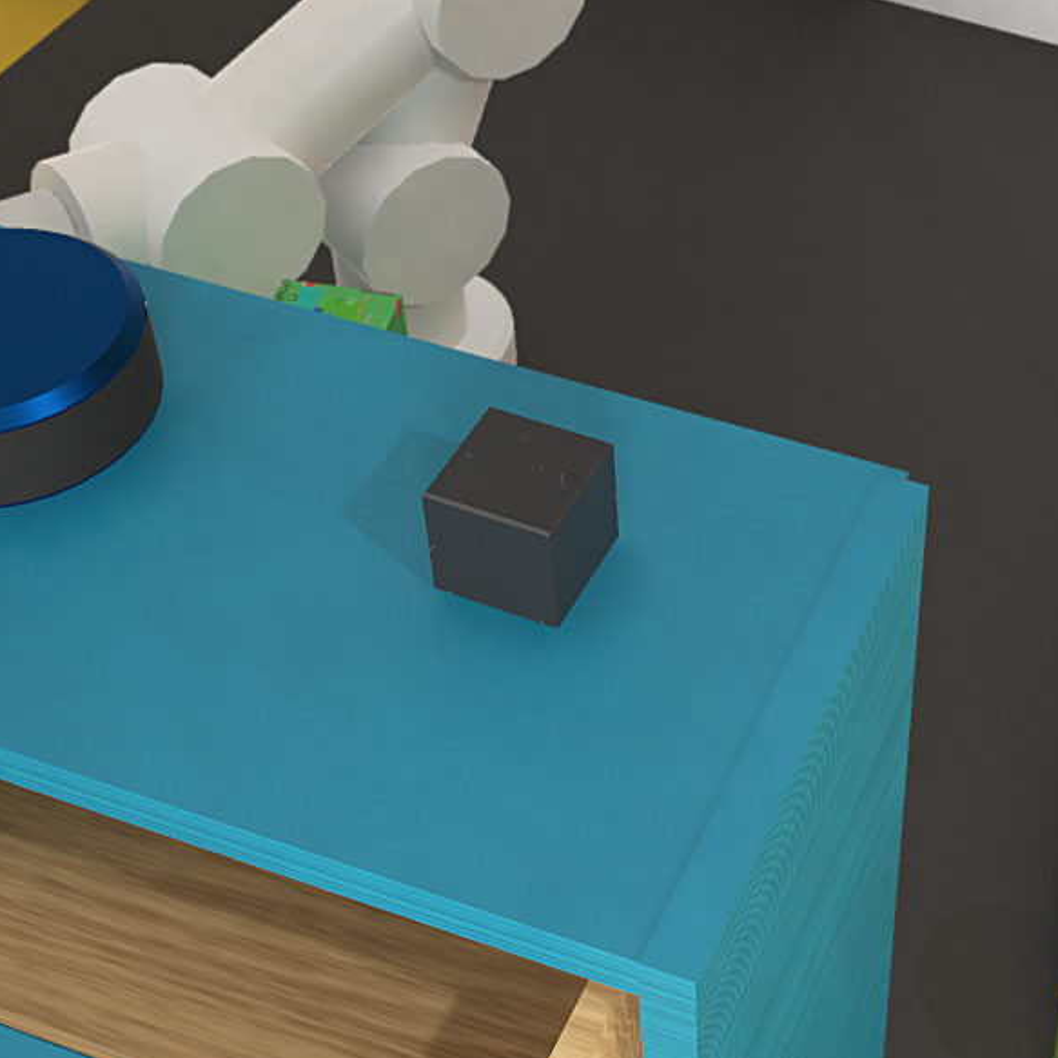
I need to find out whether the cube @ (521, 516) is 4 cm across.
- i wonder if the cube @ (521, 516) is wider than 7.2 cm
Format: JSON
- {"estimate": false}
